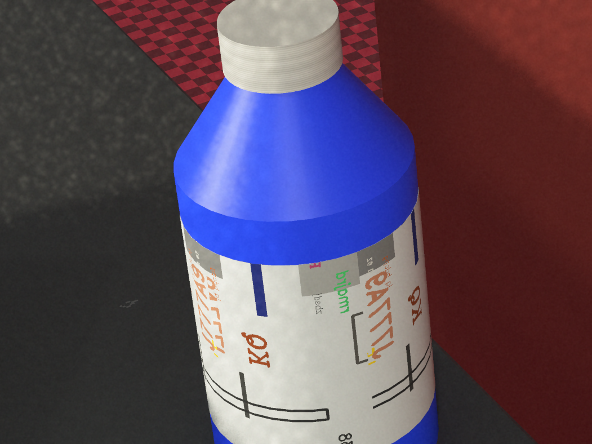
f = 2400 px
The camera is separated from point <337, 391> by 61.1 cm.
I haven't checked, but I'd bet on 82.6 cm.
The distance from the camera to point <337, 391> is 61.1 cm.
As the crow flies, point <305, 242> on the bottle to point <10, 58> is 29.7 cm.
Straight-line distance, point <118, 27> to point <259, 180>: 29.7 cm.
